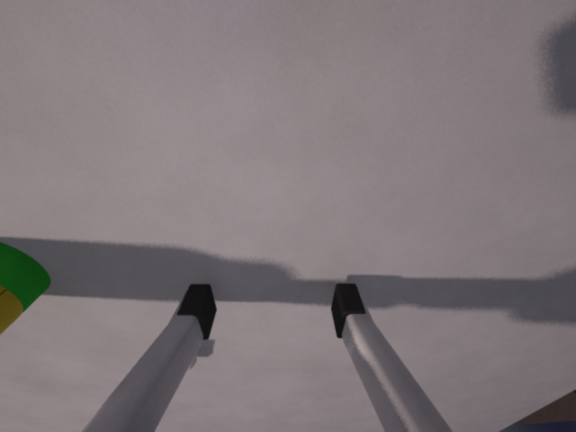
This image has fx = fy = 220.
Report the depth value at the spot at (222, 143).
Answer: 2.9 inches
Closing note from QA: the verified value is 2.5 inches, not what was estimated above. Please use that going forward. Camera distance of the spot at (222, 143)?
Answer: 2.5 inches
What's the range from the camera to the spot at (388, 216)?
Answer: 3.2 inches
